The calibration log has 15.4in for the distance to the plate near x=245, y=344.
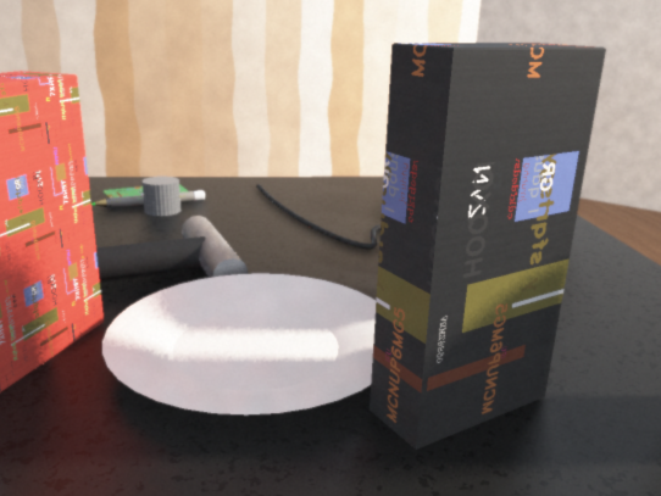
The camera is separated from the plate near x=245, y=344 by 15.4in.
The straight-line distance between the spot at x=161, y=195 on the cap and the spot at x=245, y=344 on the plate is 11.5in.
